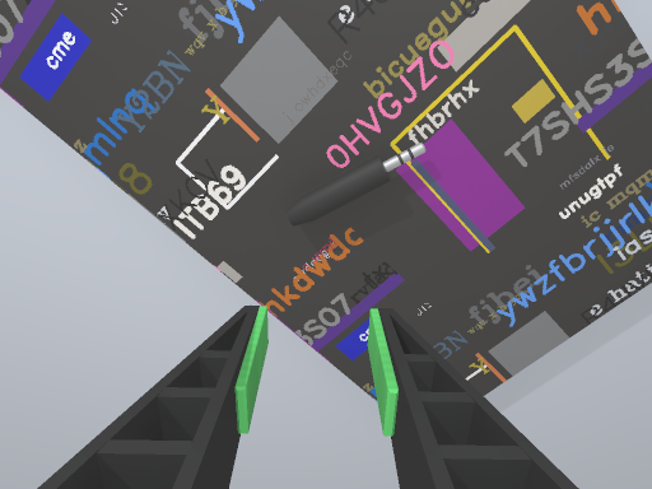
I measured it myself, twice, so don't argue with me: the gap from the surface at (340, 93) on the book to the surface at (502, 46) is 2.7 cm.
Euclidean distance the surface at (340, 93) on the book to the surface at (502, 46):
2.7 cm
